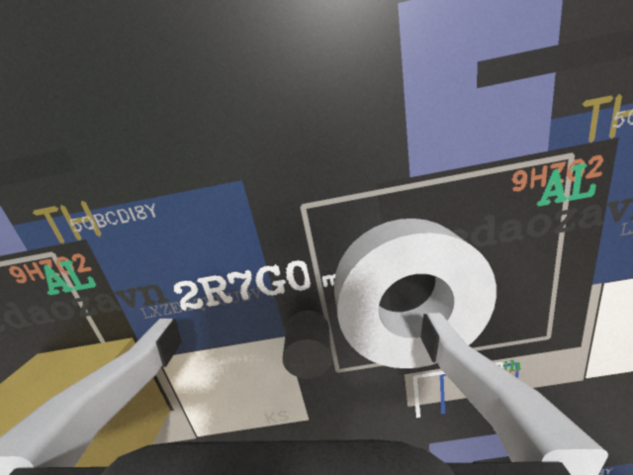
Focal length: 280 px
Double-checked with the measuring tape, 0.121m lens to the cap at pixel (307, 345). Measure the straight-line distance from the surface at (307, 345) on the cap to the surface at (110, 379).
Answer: 0.069m
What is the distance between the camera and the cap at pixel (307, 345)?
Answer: Using the given value, 0.121m.
